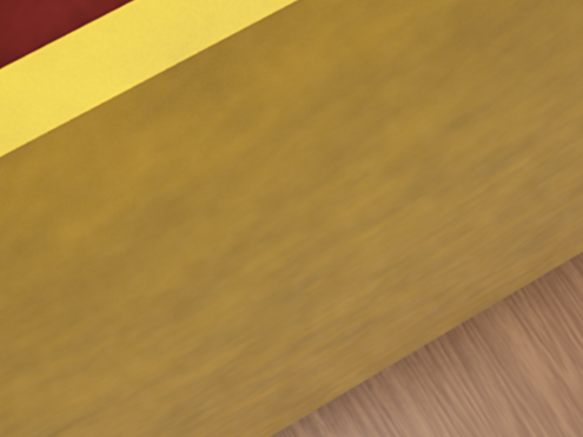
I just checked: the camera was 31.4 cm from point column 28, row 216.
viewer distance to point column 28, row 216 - 31.4 cm
